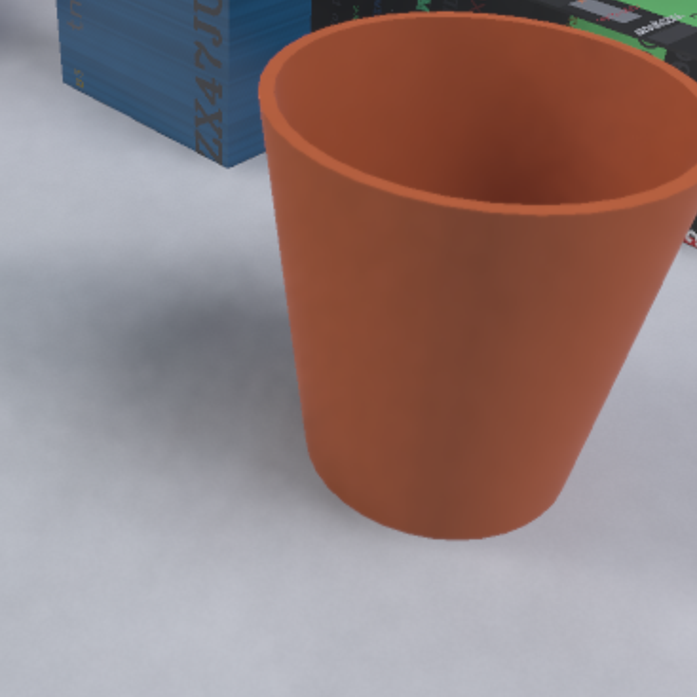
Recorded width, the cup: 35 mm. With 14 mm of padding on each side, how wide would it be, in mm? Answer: 63 mm
